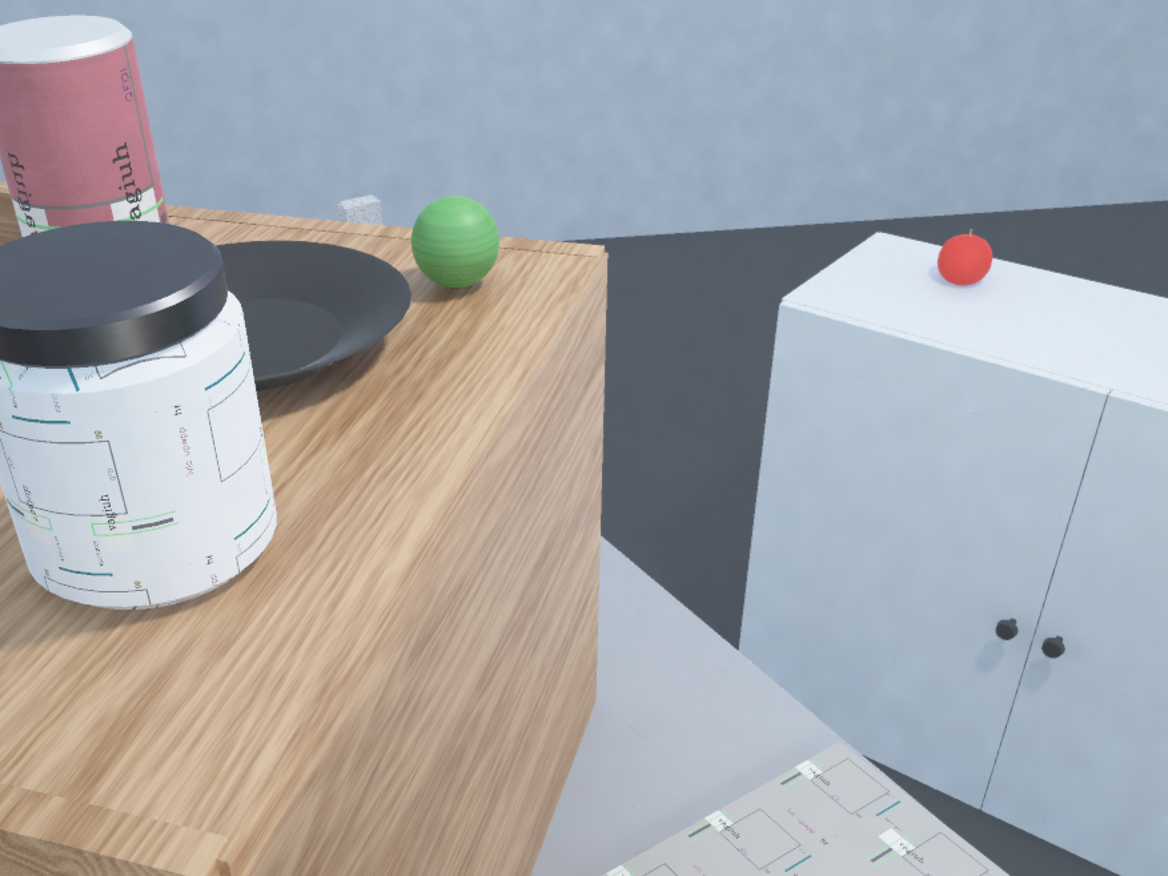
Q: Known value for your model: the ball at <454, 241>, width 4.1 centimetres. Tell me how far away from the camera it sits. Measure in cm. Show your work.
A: True span ~ 4.1 cm (given)
Edge pixels: (423, 273), (486, 211)
Apparent span = sqrt((486 - 423)**2 + (273 - 211)**2) = 88 px
Focal length ~ 1230 px
Depth = focal length * true span / apparent span = 1230 * 4.1 / 88 = 57.3 cm
